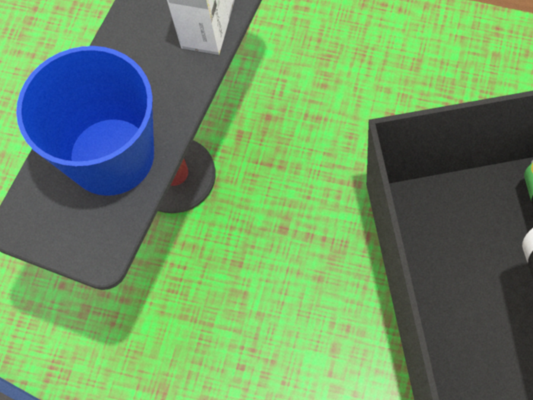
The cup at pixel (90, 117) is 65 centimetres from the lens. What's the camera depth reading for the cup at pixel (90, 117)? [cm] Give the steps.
Depth = 65.0 cm, as given
So the depth is 65.0 cm.
